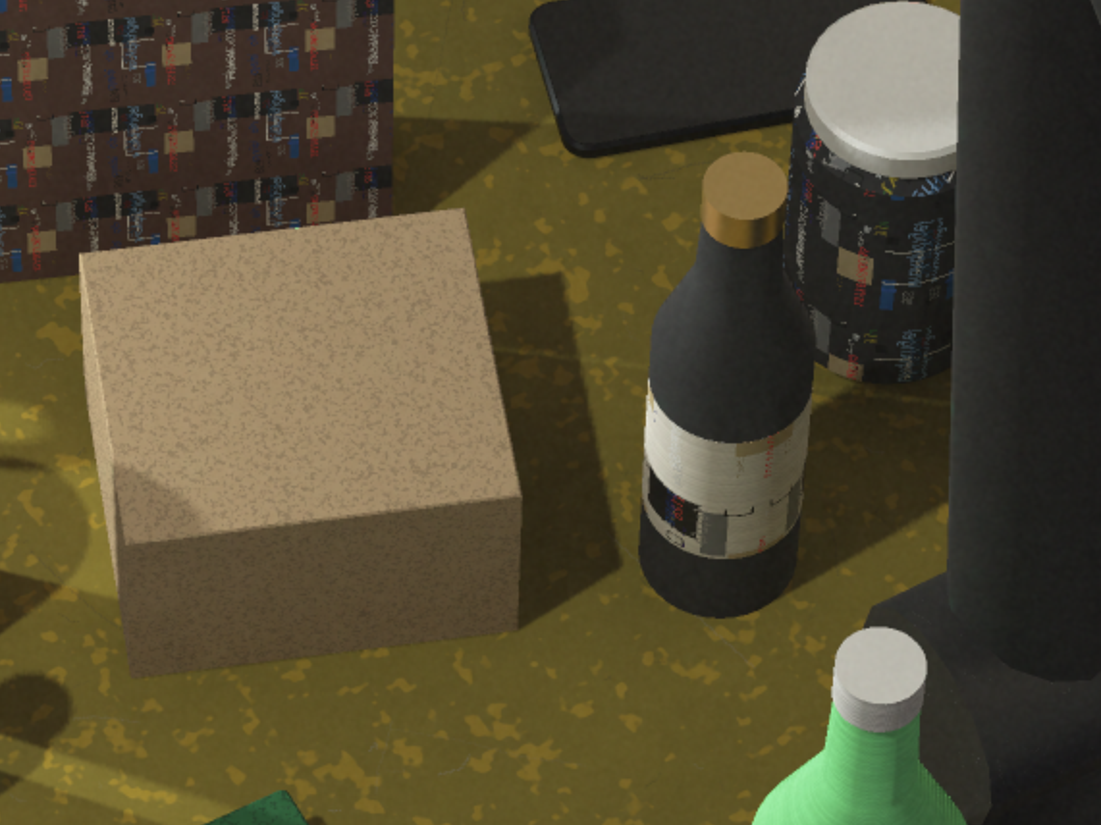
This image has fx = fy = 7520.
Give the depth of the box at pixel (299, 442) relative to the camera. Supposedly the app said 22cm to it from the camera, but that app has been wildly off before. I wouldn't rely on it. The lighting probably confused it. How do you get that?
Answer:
Real size ≈ 15.1 cm
Opposite edges: (96, 467), (504, 416)
Size in the image = √((504 − 96)² + (467 − 416)²) = 411 px
Distance = focal length × real size / size in the image = 7520 × 15.1 / 411 = 276.3 cm
